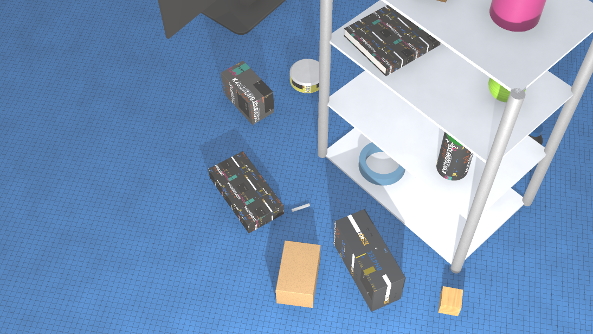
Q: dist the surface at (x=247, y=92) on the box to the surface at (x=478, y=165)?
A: about 0.55 m
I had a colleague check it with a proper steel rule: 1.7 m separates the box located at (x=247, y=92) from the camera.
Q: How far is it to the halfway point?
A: 0.85 m
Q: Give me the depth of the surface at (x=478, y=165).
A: about 1.45 m
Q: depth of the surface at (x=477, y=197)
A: about 1.29 m
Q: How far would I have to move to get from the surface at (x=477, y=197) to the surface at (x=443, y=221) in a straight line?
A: about 0.3 m
